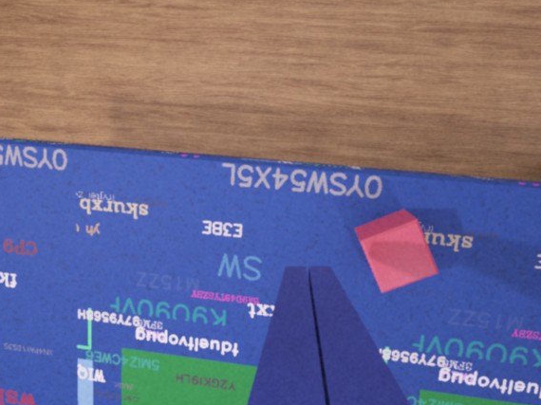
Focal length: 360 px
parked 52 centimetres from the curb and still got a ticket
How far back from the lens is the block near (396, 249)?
About 16.6 centimetres from the camera.
